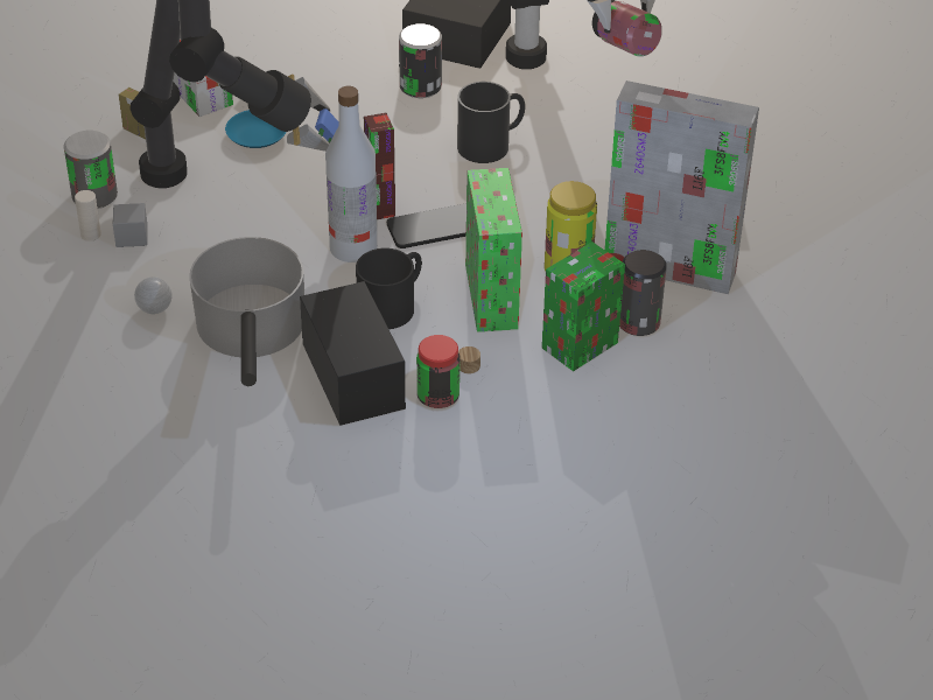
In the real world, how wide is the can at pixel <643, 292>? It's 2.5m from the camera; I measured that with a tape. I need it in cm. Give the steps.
Depth = 250.0 cm (given)
Edges: (623, 291), (663, 294)
Size in pixels = √((663 − 623)² + (294 − 291)²) = 40 px
Focal length ≈ 1940 px
Actual size = depth × size in pixels / focal length = 250.0 × 40 / 1940 = 5.2 cm
